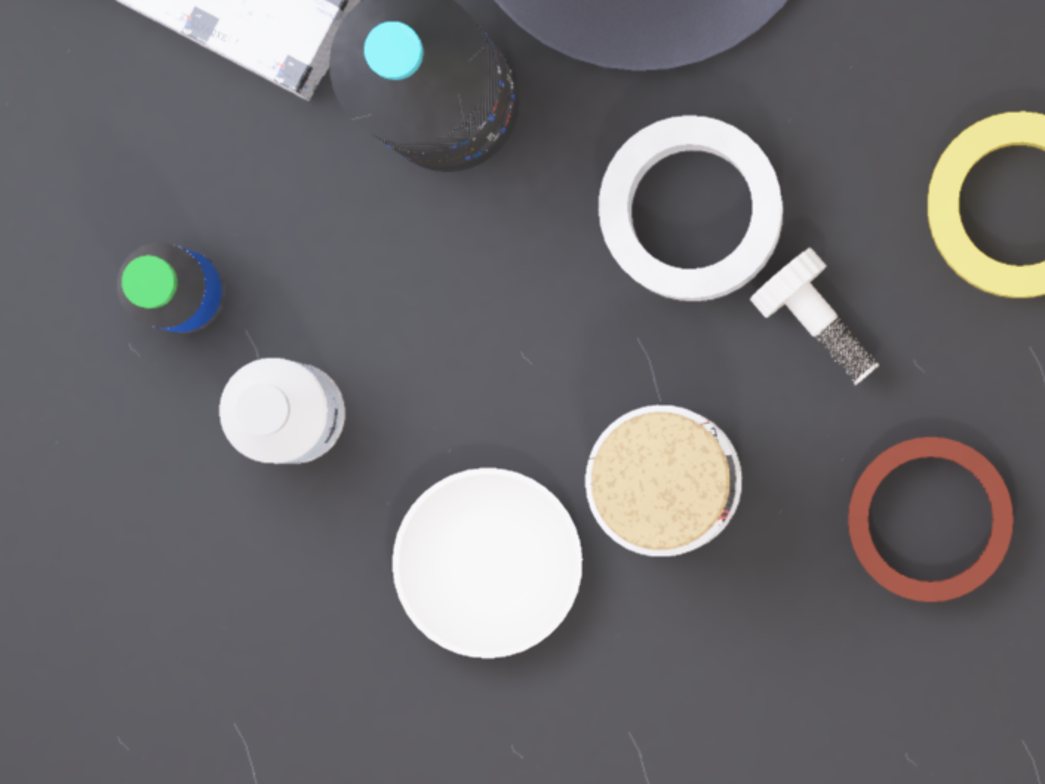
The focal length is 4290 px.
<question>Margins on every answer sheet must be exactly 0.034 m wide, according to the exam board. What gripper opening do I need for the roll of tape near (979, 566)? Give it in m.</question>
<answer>In reality, the roll of tape near (979, 566) is 0.1 m wide.</answer>
